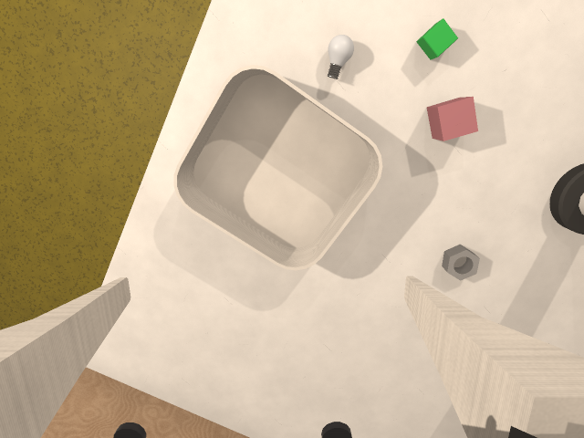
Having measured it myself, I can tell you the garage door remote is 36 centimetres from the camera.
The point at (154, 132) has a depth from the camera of 131 centimetres.
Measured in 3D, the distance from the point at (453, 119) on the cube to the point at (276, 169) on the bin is 21 centimetres.
